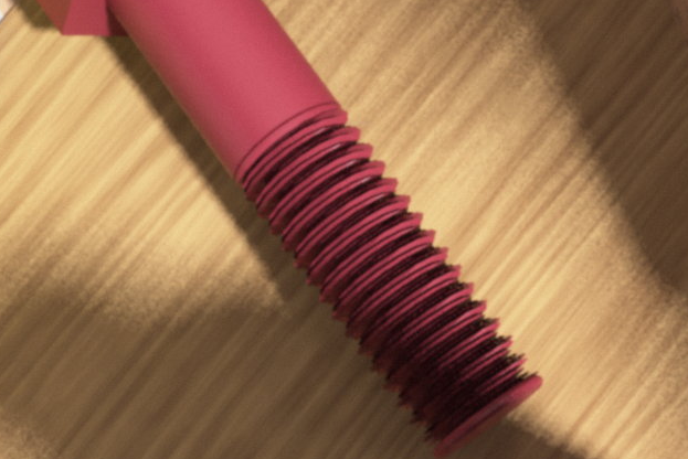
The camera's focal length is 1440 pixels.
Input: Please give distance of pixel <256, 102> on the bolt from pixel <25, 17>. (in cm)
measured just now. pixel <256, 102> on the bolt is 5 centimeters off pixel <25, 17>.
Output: 5
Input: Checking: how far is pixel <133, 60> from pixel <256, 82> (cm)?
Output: 3
